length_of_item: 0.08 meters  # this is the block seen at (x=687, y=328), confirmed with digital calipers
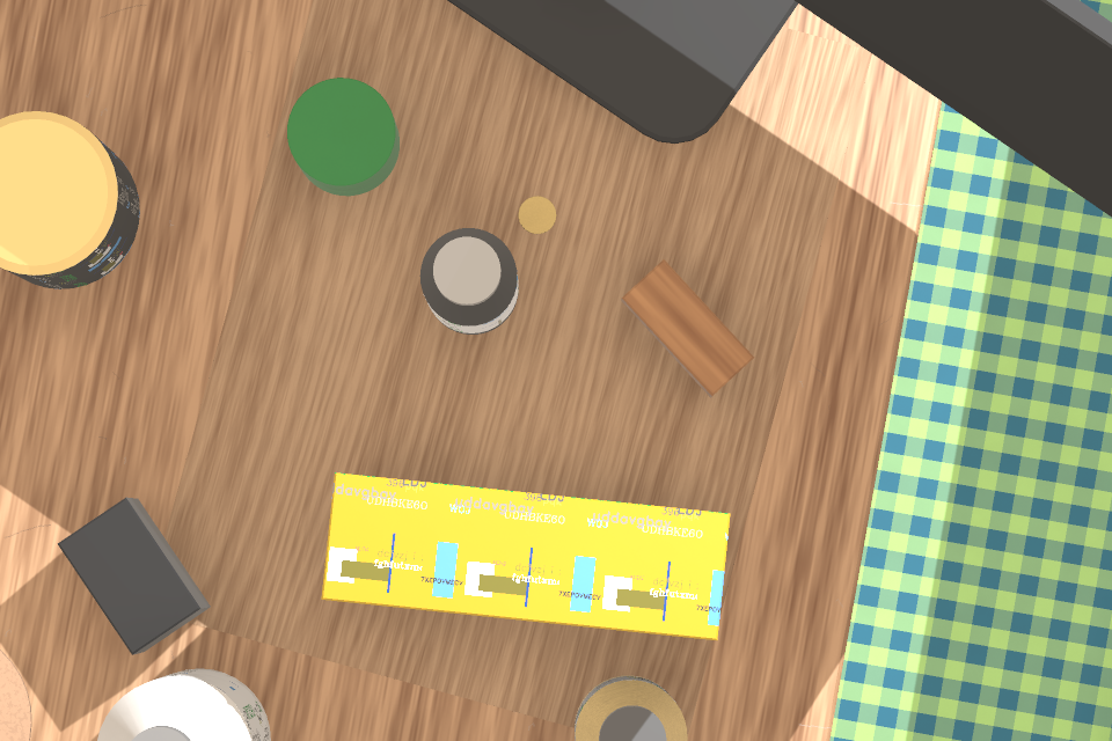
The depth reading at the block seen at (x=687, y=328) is 2.51 meters.
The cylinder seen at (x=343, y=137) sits 2.47 meters from the camera.
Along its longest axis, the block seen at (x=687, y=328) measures 0.08 meters.
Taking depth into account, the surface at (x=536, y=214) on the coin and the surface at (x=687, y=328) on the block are 0.12 meters apart.
